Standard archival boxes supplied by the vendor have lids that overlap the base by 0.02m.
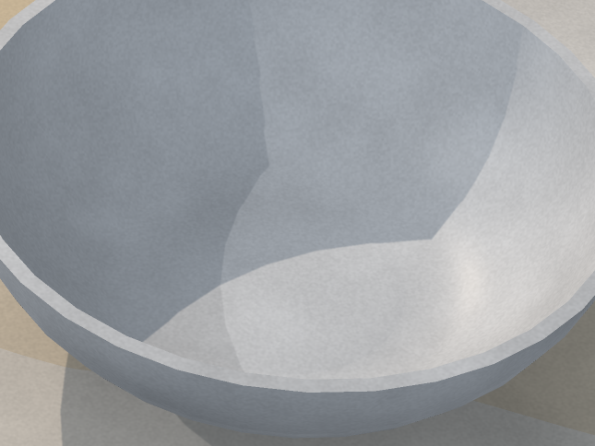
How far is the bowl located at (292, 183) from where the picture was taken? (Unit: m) 0.48
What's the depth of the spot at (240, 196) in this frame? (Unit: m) 0.47
